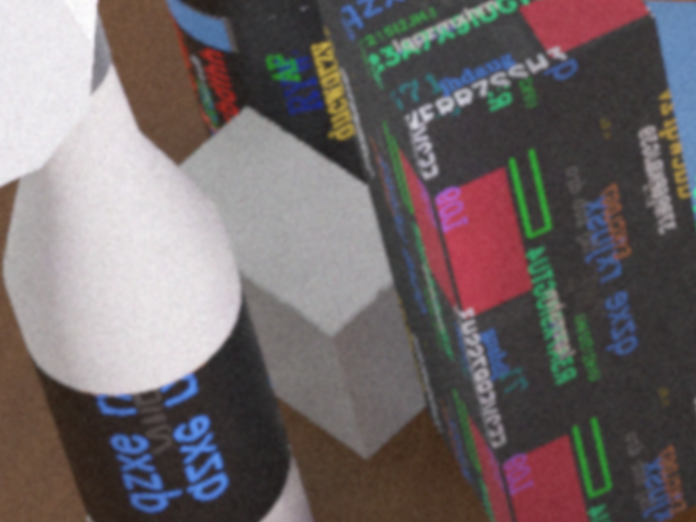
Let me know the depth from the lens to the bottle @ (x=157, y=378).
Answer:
1.49 metres
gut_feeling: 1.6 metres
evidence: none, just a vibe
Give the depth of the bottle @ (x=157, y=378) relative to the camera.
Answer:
1.49 metres
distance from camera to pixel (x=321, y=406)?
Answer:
1.61 metres
